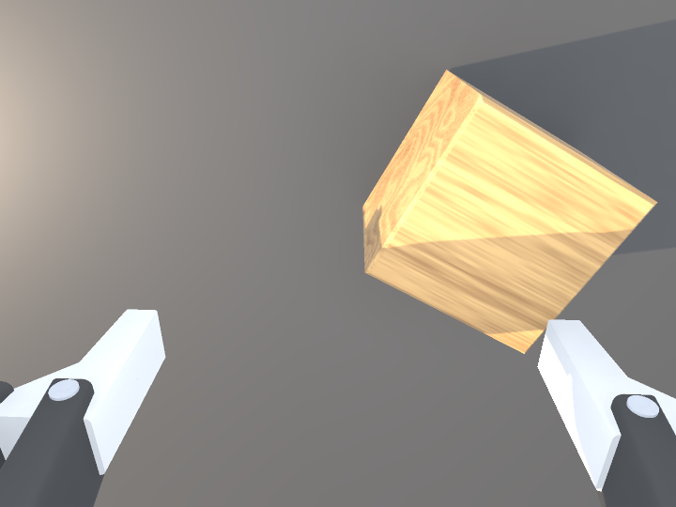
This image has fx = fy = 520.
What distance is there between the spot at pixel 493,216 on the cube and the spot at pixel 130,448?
About 157mm.
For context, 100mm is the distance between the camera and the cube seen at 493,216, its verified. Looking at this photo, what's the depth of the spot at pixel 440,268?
About 105mm.
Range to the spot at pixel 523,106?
About 130mm.
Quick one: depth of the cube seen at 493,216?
100mm.
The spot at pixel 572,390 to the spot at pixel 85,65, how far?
About 132mm.
